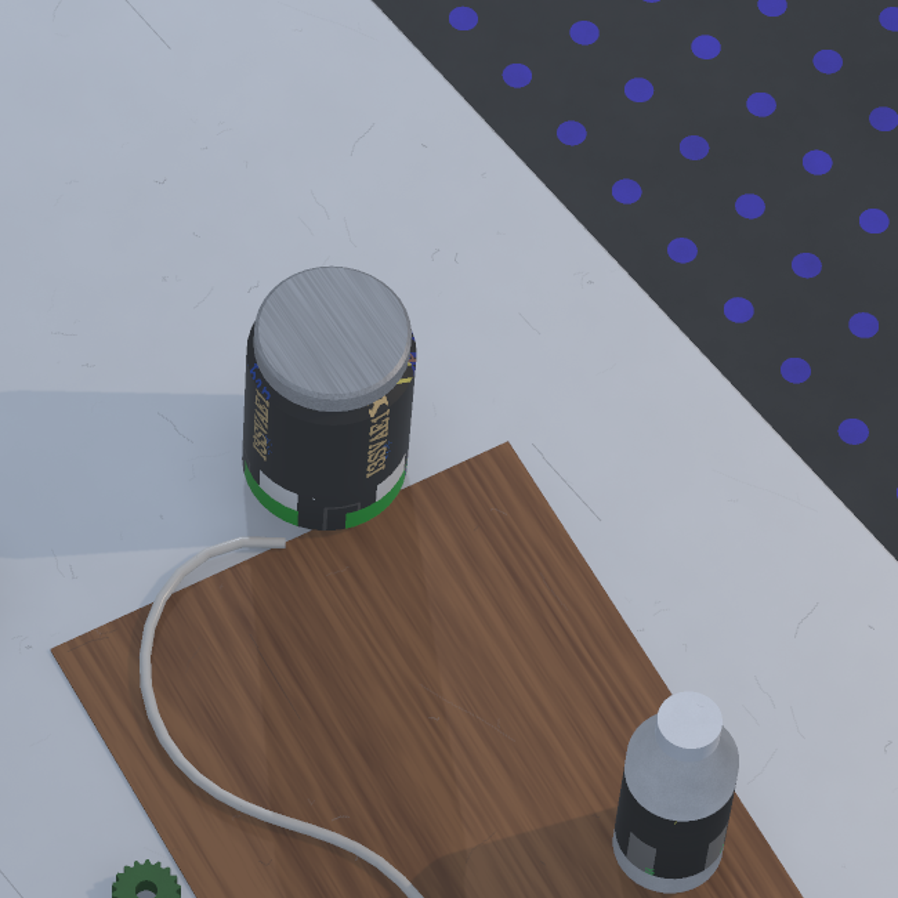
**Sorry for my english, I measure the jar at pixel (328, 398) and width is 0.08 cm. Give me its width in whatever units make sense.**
0.08 cm can't be right. It looks like about 0.08 metres.

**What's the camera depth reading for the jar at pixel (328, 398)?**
2.9 metres

